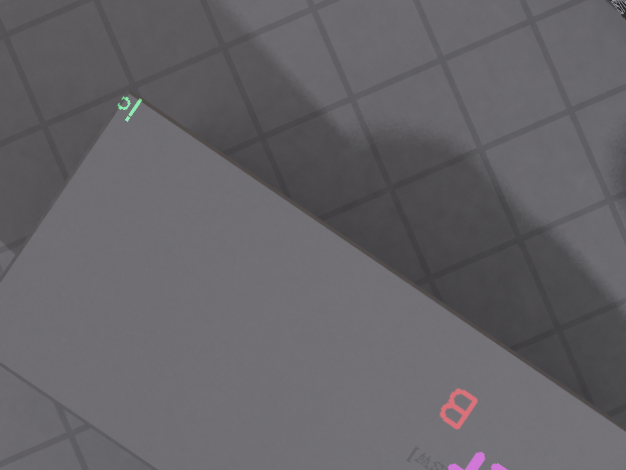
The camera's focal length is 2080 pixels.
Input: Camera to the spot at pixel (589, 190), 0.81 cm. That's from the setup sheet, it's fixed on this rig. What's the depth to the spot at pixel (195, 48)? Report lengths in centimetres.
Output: 63.9 cm
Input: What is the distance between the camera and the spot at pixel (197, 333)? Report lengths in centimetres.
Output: 43.9 cm
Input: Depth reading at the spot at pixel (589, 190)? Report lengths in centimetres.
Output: Roughly 64 cm. The 0.81 cm figure must have the wrong number or unit.
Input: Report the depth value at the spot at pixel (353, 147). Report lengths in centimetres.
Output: 64 cm
